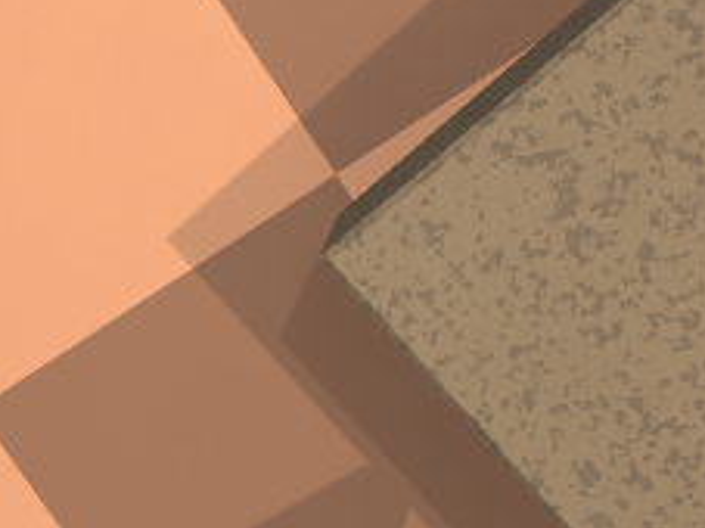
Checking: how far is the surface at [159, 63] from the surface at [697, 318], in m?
0.062 m
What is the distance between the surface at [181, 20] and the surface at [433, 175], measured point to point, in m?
0.039 m
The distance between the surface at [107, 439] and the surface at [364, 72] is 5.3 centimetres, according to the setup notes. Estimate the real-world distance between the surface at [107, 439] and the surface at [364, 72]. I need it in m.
0.053 m
